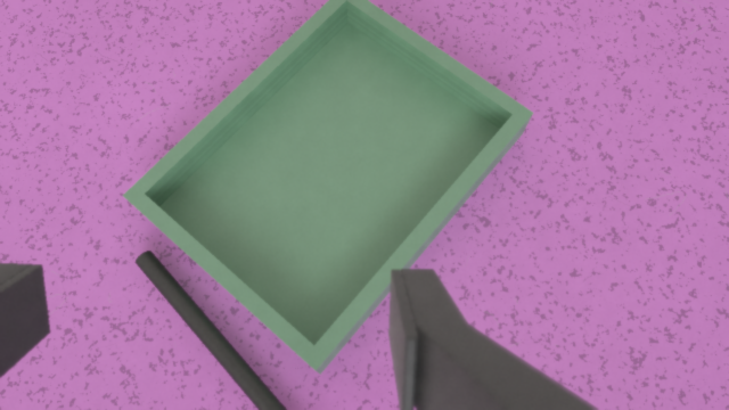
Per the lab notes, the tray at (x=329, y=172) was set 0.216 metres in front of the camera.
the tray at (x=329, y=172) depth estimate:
0.216 metres
